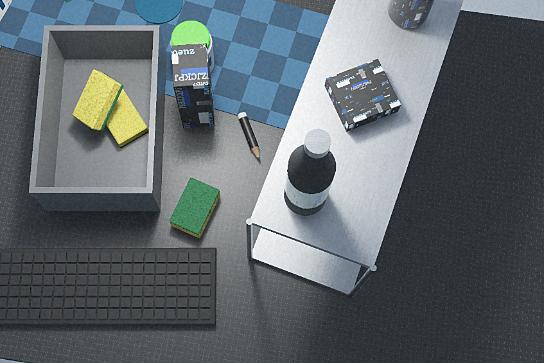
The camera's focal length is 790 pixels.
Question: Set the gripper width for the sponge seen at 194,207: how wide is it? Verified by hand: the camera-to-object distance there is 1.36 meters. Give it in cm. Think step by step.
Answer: Distance from the camera = 136.0 cm (as stated)
Edge pixels: (179, 200), (210, 215)
Span in pixels = sqrt((210 - 179)^2 + (215 - 200)^2) = 34 px
Real span = distance from the camera * span in pixels / focal length = 136.0 * 34 / 790 = 5.9 cm
